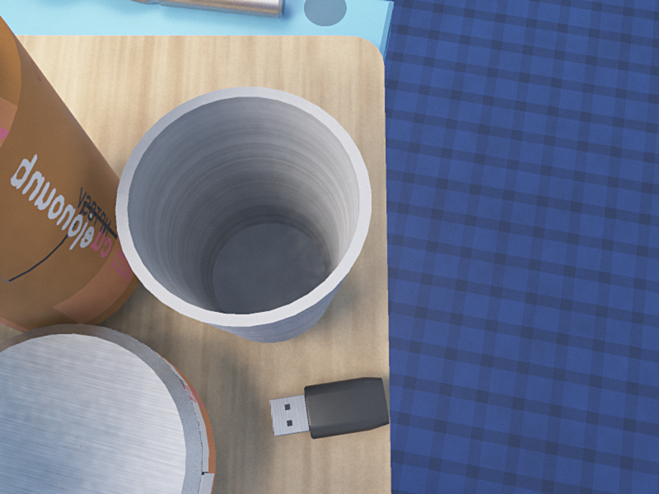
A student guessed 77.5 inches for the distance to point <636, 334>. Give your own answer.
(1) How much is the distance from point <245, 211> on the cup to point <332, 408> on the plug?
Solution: 2.9 inches
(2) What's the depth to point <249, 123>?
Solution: 8.4 inches
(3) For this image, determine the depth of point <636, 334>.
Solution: 36.3 inches
